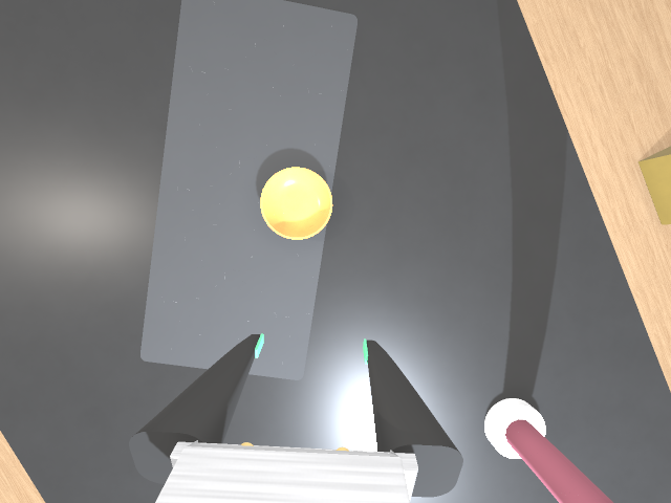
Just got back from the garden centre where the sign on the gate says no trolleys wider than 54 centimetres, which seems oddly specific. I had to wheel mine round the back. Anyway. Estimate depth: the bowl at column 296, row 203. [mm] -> 403 millimeters
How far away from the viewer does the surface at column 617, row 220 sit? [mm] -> 1091 millimeters
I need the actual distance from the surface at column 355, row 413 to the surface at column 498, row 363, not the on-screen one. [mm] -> 245 millimeters
